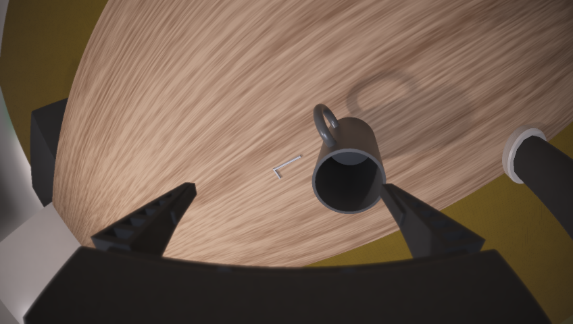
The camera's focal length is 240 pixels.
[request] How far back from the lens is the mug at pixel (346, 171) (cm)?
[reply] Roughly 30.3 centimetres.
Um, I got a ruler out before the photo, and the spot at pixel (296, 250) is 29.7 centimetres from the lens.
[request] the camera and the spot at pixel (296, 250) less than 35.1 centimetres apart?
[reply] Yes
